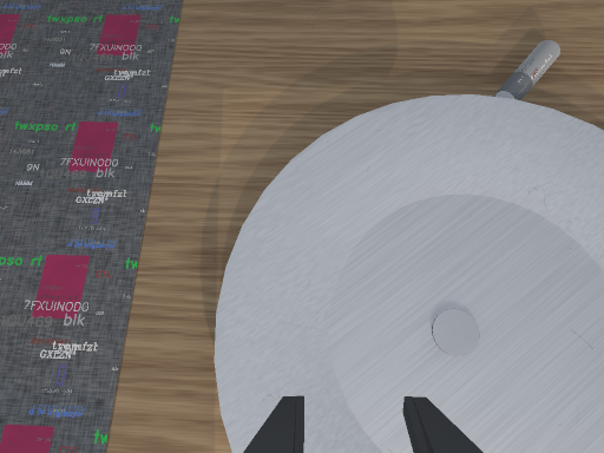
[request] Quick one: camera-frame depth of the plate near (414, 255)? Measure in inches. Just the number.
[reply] 8.7
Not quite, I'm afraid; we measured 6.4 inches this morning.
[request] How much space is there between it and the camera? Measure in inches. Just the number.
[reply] 6.4
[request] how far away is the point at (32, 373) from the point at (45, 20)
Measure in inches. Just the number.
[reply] 28.4
